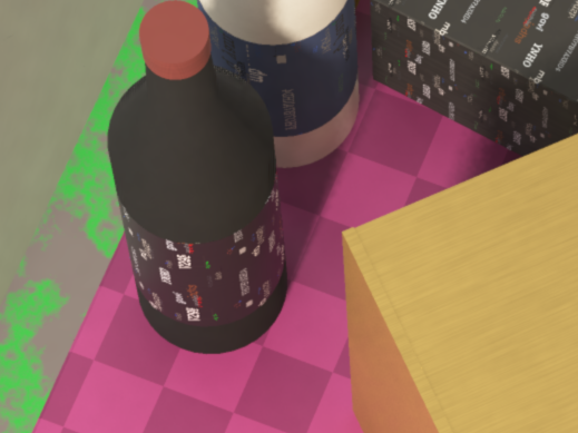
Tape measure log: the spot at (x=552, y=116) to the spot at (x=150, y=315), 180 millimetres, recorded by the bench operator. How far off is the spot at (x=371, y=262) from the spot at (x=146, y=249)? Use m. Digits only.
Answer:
0.14
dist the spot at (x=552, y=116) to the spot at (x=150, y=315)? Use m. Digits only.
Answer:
0.18
